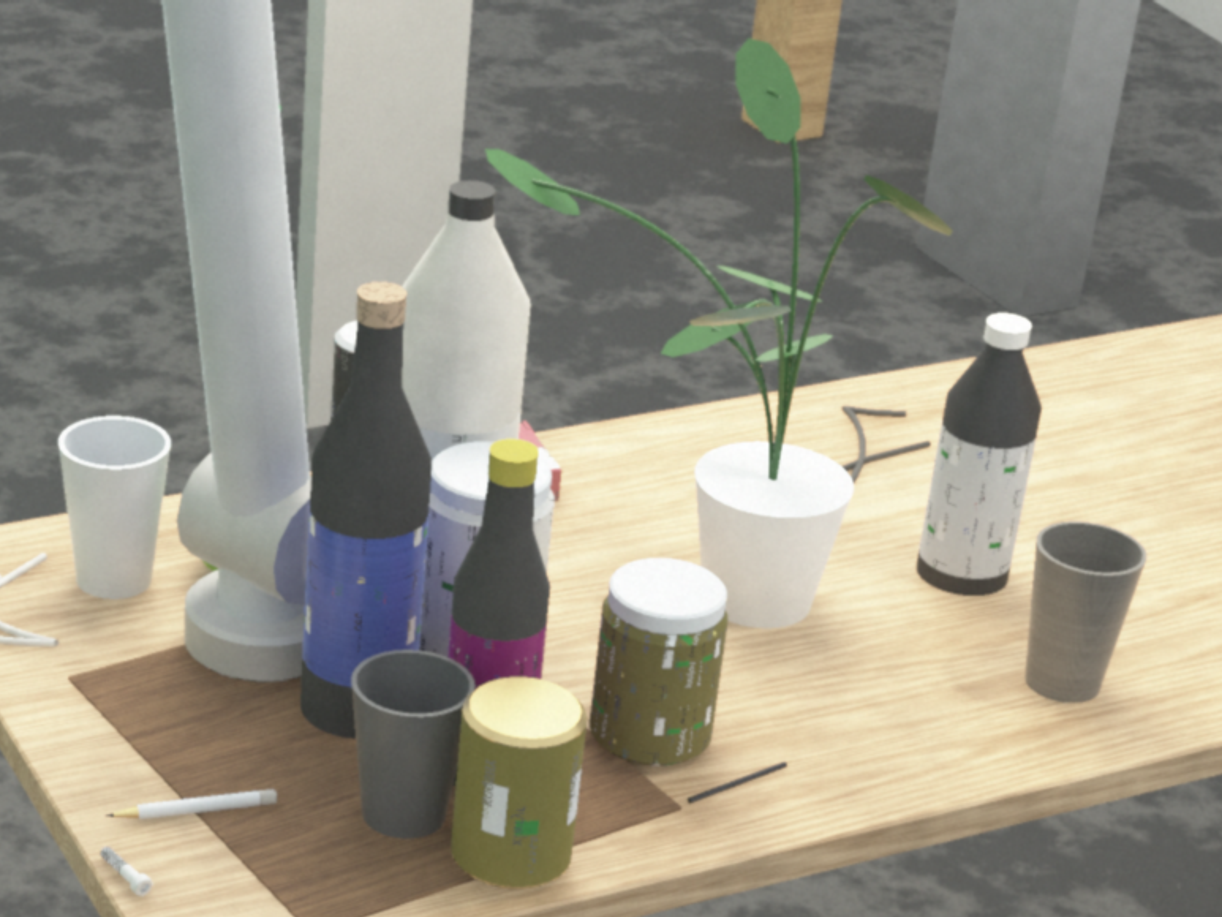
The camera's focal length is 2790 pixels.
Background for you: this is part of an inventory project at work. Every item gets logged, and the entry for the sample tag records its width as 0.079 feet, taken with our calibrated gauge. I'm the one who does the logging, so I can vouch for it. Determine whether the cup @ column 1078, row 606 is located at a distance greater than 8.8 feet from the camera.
No.
